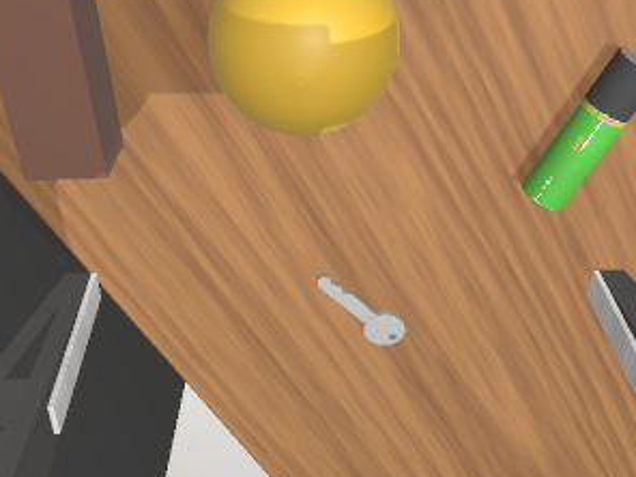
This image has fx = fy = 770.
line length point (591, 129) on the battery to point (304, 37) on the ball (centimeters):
12.6
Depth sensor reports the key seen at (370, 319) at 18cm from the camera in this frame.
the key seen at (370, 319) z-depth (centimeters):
18
